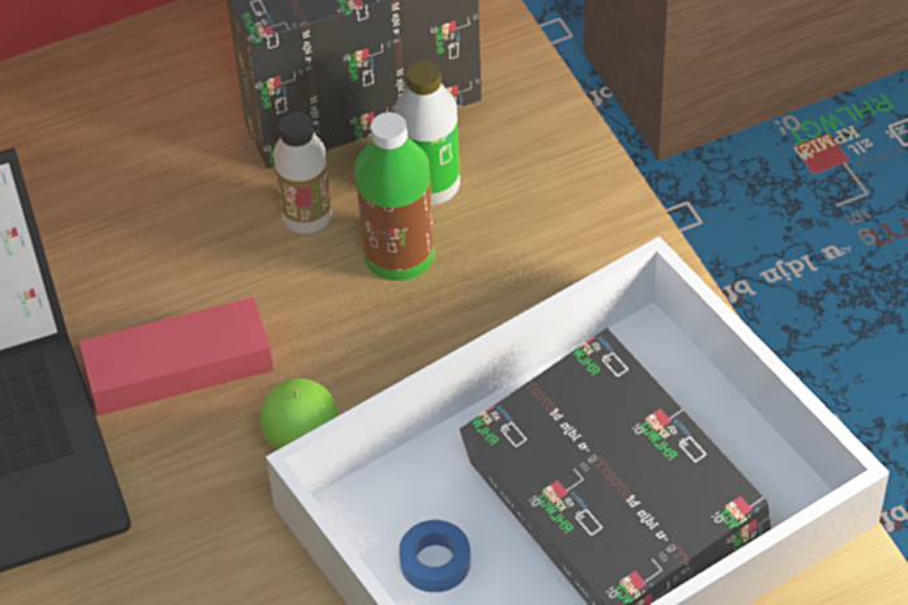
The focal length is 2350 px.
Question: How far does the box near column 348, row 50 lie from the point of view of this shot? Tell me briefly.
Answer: 2.13 m or so.

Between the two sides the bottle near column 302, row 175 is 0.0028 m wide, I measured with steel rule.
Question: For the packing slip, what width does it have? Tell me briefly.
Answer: Roughly 0.04 m. The 0.0028 m figure must have the wrong number or unit.

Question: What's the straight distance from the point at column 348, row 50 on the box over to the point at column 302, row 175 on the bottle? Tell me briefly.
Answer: The distance is about 0.13 m.

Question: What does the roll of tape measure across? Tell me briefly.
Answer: 0.06 m wide.

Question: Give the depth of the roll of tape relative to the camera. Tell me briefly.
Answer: The depth is 1.9 m.

